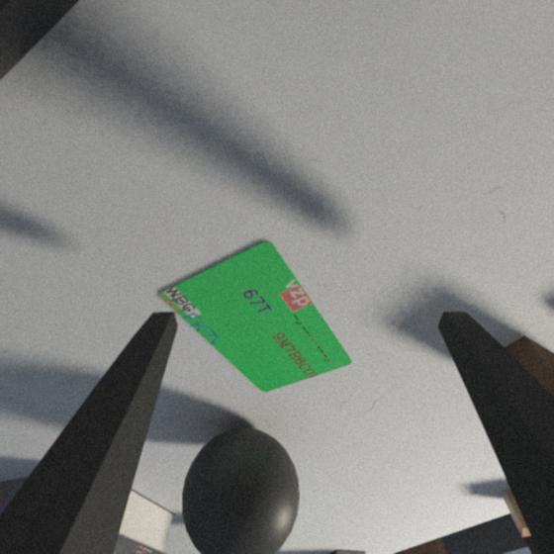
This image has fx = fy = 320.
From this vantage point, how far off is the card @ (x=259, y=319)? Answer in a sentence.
The card @ (x=259, y=319) is at a depth of 14 cm.
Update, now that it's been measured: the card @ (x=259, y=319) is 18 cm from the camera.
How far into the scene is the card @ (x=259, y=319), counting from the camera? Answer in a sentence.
The camera is separated from the card @ (x=259, y=319) by 18 cm.
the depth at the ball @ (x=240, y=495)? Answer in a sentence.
The depth of the ball @ (x=240, y=495) is 20 cm.
